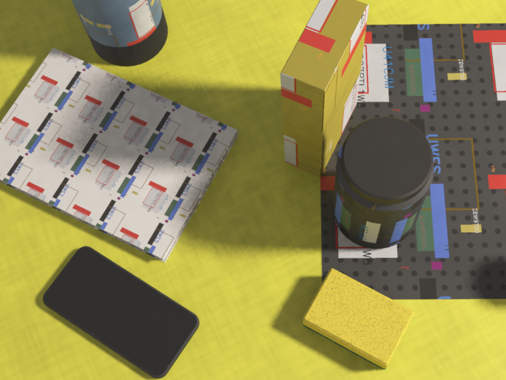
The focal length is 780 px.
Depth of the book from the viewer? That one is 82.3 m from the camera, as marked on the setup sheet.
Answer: It looks closer to 82.3 centimeters, so I'd double-check that 82.3 m.
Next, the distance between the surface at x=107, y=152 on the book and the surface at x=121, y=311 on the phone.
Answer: Around 17.1 centimeters.
